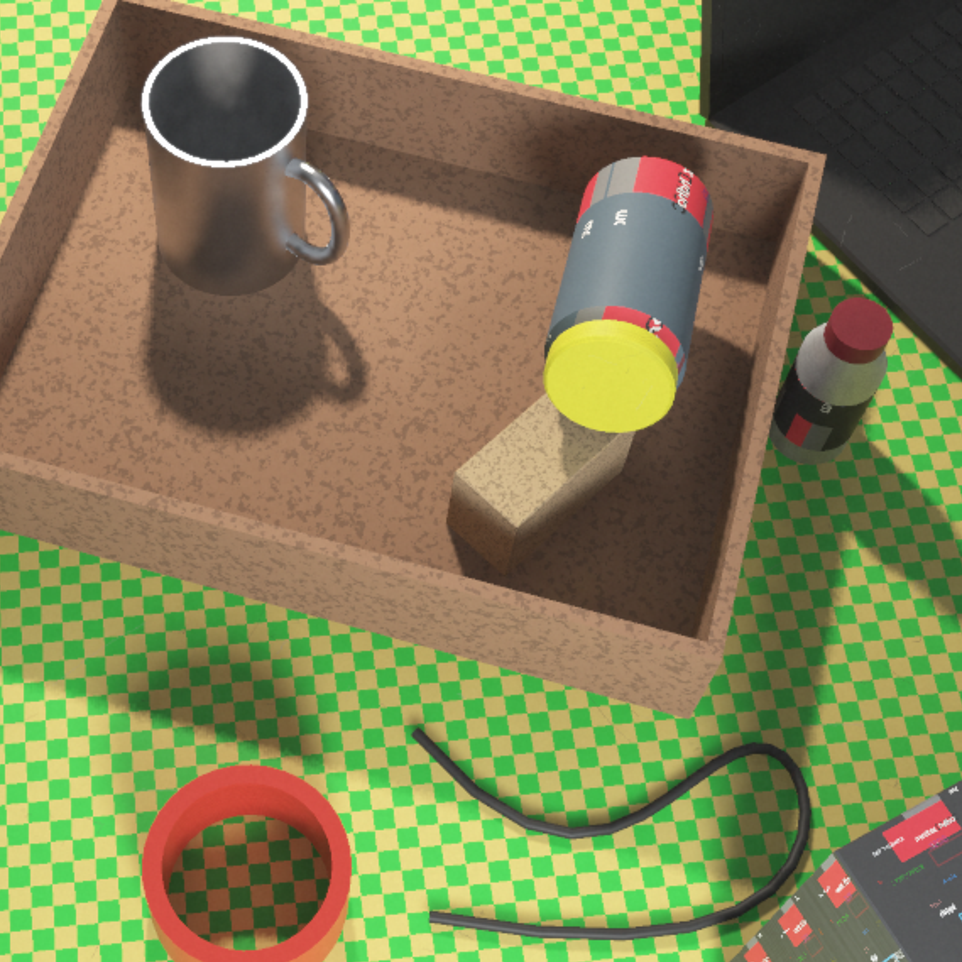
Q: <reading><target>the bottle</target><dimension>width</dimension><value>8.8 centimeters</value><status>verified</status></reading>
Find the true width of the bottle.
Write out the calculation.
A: Real size = 8.8 cm (from the question)
So the width is 8.8 cm.
